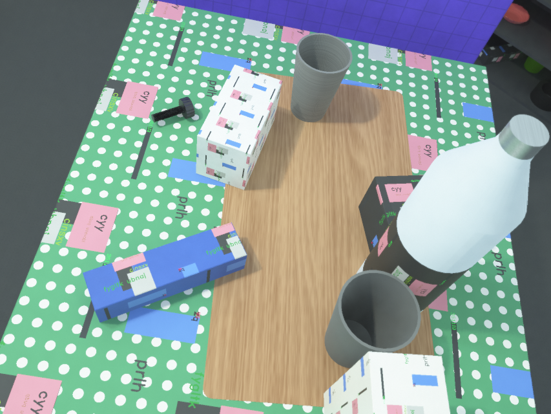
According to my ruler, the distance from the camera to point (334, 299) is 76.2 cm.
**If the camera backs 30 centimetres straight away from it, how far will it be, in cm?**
106.2 centimetres

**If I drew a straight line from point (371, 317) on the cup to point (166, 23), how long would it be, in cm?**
roughly 68.6 centimetres

